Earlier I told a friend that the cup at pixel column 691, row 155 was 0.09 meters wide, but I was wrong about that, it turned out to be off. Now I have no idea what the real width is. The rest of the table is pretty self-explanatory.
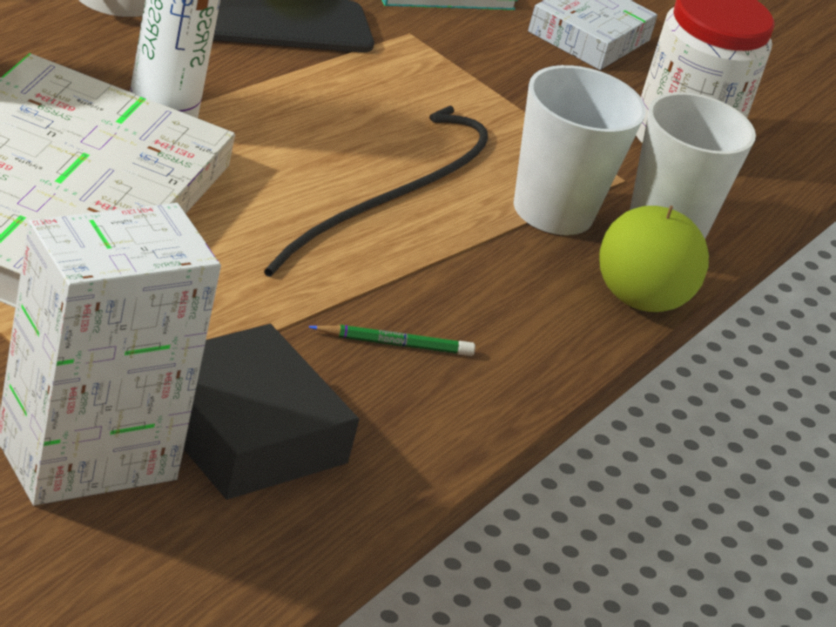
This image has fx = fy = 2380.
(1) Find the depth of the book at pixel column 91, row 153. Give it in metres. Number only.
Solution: 1.68
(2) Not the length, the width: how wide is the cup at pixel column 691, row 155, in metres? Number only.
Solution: 0.07
